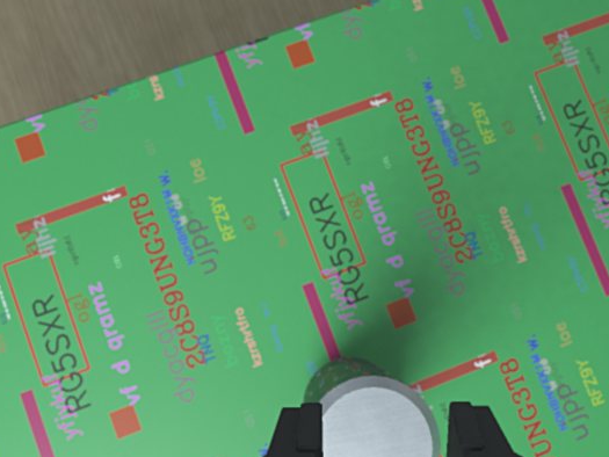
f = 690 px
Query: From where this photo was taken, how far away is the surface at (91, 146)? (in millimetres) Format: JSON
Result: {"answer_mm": 410}
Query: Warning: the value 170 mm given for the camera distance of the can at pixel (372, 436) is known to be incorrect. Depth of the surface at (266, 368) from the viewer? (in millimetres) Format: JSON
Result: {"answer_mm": 394}
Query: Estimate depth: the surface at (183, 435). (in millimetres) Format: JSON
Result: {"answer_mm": 389}
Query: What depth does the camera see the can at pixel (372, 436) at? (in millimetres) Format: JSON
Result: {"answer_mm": 259}
